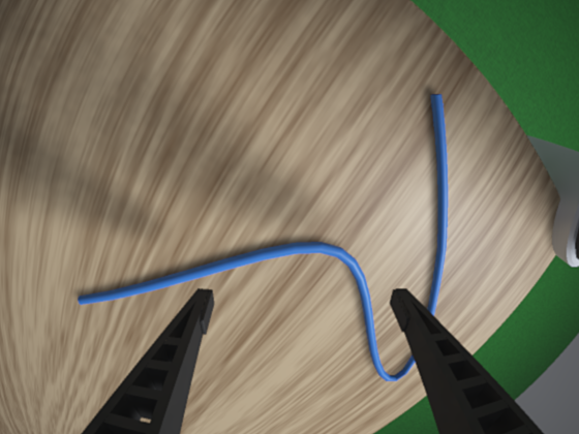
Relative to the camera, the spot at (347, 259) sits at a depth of 14.1 cm.
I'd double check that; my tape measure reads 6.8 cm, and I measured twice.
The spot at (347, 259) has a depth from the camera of 6.8 cm.
